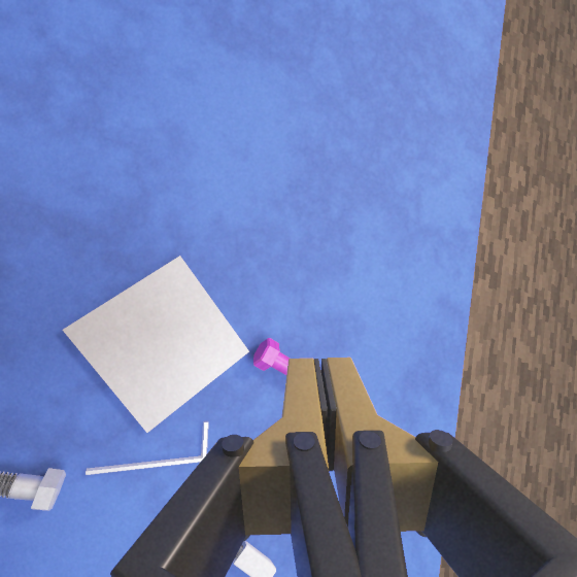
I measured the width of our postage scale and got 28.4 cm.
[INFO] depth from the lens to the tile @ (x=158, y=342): 21.5 cm
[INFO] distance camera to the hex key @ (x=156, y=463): 21.2 cm
